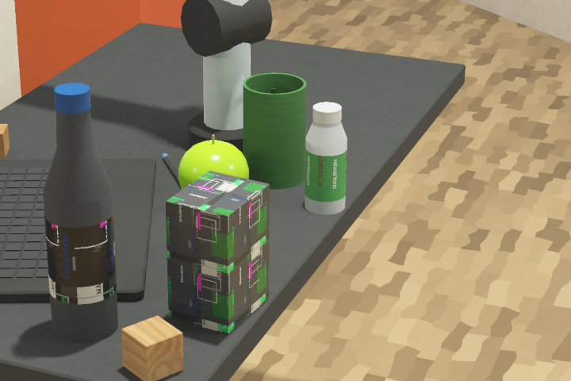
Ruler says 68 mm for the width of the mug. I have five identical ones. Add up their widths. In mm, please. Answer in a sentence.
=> That would be 340 mm.
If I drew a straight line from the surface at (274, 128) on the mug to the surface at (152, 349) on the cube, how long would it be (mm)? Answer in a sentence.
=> A straight line from the surface at (274, 128) on the mug to the surface at (152, 349) on the cube would be 413 mm long.
